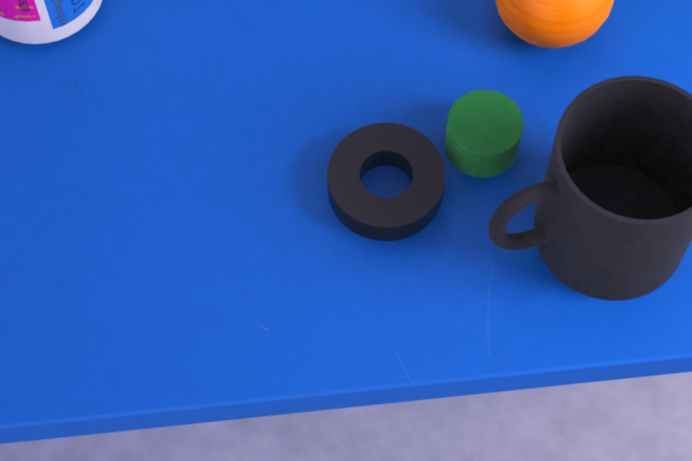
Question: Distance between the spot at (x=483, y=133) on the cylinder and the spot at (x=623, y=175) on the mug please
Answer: Approx. 91mm.

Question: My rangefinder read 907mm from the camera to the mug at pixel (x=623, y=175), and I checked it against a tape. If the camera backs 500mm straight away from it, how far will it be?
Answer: 1407mm.

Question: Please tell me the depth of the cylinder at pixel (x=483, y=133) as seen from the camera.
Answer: Approx. 890mm.

